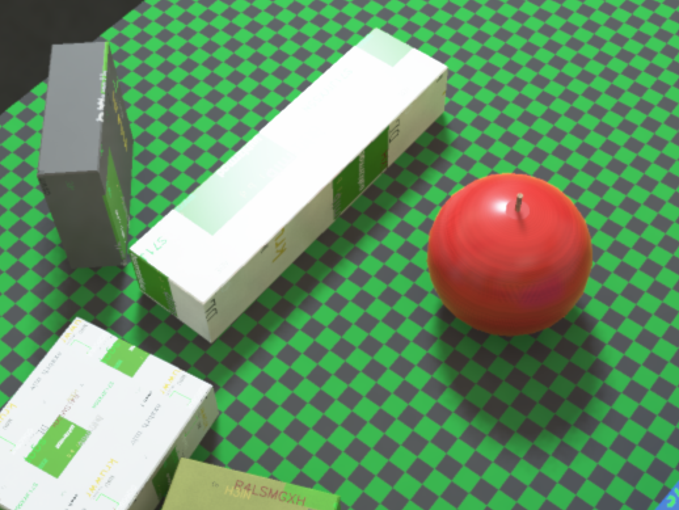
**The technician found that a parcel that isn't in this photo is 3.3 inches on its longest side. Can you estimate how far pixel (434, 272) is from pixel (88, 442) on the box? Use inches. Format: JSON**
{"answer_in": 6.7}

